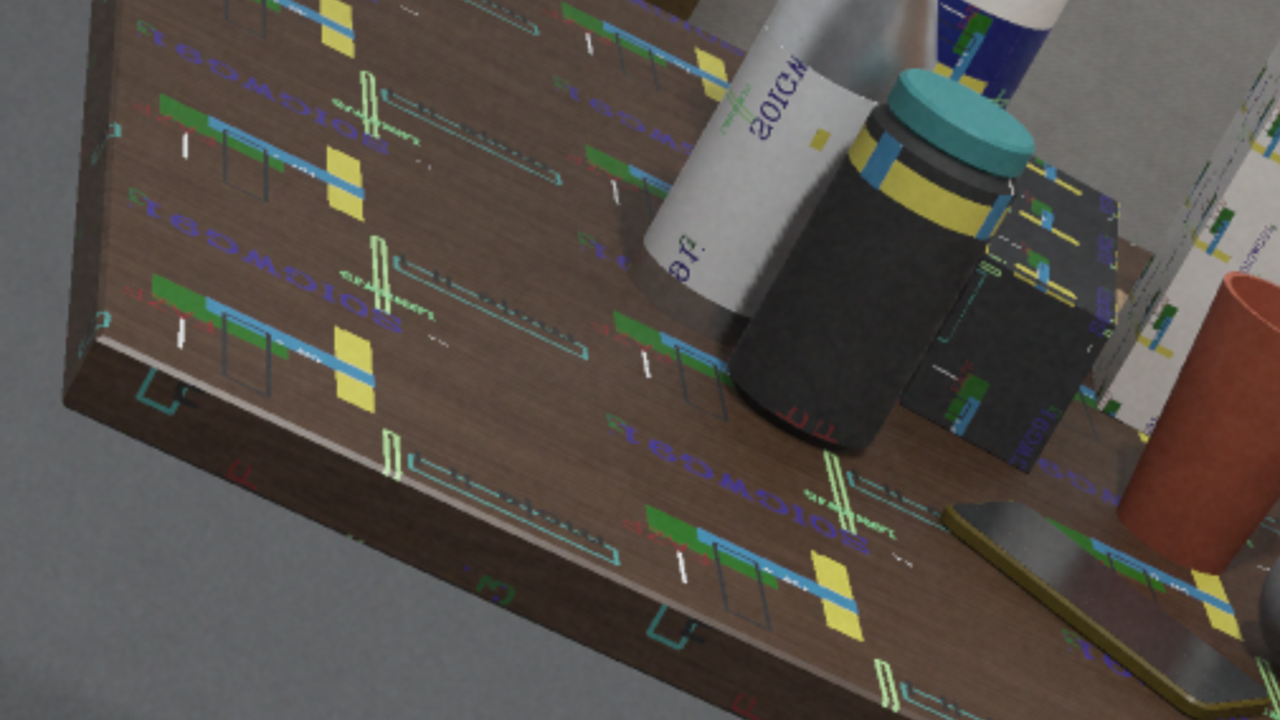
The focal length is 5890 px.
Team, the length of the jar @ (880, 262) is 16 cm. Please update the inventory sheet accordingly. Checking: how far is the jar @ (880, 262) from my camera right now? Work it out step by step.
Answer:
Physical span = 16.0 cm, as given
Endpoints: (782, 430), (977, 95)
Apparent span = √((977 − 782)² + (430 − 95)²) = 388 px
Depth = focal length × physical span / apparent span = 5890 × 16.0 / 388 = 242.9 cm
